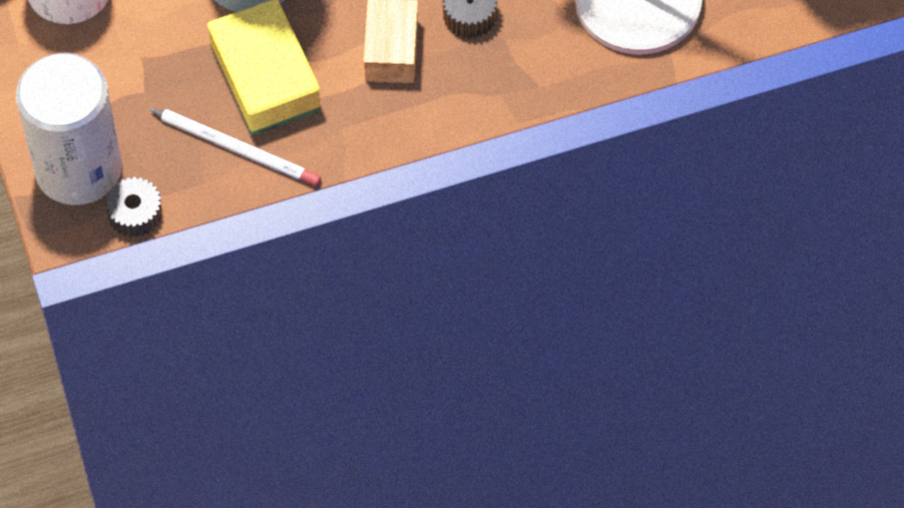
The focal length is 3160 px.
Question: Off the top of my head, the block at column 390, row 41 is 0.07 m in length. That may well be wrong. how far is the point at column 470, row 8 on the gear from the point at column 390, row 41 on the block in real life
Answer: 0.07 m

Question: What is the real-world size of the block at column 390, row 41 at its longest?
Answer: 0.06 m

